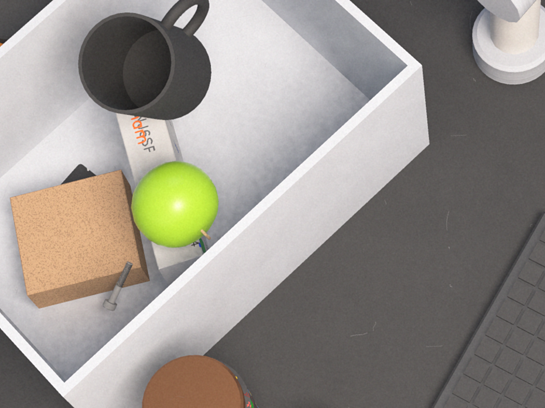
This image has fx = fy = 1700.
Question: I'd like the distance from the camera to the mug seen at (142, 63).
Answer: 1.43 m

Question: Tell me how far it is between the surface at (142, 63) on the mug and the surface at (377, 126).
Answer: 0.21 m

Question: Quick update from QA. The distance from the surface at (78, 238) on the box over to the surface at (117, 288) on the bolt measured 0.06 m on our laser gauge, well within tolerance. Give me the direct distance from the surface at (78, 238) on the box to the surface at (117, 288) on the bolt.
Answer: 0.06 m

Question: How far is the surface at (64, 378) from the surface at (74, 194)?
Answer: 0.17 m

